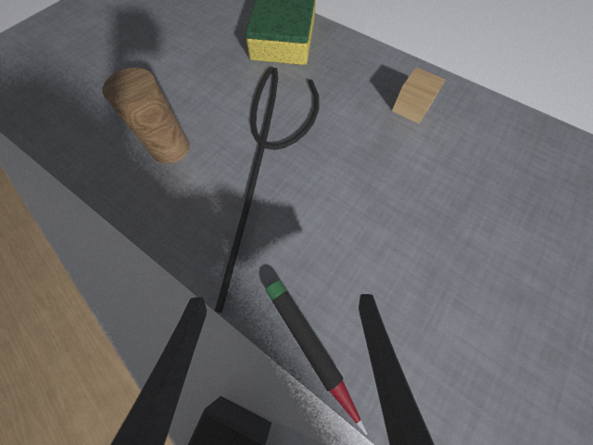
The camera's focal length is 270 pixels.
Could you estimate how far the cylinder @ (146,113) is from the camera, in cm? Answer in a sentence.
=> It's about 17.6 centimetres away.
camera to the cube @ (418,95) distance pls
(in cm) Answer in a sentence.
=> It's about 22 centimetres away.
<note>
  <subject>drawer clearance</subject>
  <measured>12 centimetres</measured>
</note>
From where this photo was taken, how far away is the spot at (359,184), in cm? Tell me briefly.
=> 21.6 centimetres, roughly.
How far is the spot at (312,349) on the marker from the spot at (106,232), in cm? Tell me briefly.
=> ~17.2 centimetres
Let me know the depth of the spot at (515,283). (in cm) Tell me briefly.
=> Roughly 18.5 centimetres from the viewpoint.
